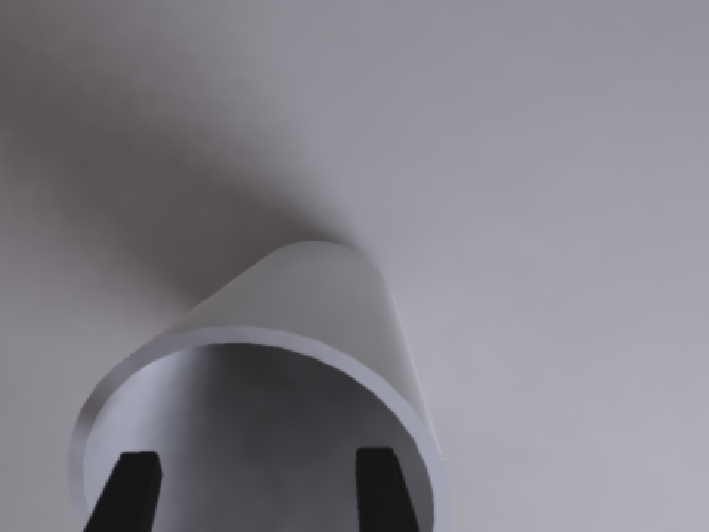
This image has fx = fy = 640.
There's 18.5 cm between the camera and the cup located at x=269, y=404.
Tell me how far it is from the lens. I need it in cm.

The distance between the lens and the cup located at x=269, y=404 is 18.5 cm.

